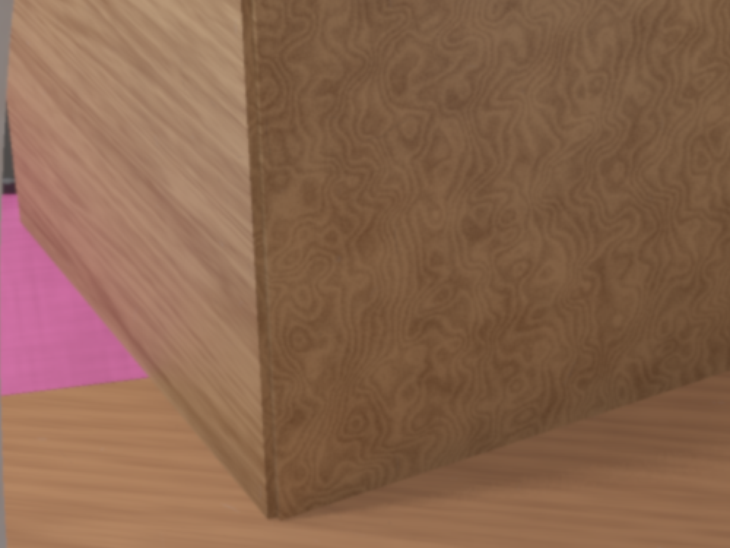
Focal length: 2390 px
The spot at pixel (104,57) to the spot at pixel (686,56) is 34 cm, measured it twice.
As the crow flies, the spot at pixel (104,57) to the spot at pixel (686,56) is 34 cm.
